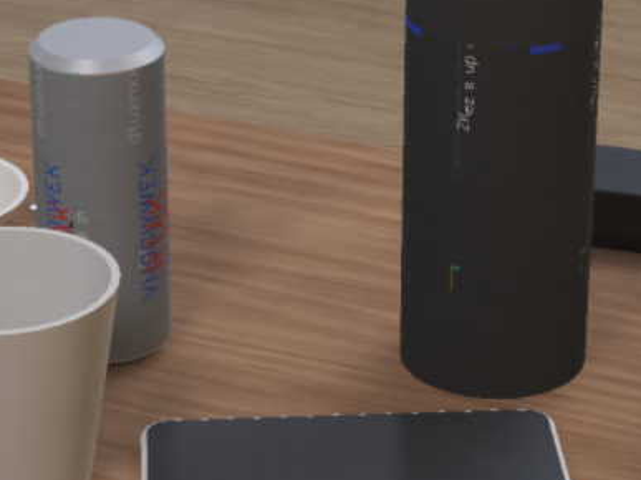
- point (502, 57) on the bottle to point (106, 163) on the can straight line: 16.2 cm
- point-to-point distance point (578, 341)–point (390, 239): 14.6 cm
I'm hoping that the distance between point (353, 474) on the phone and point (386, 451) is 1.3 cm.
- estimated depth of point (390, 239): 122 cm
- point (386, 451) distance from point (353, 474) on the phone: 2.1 cm
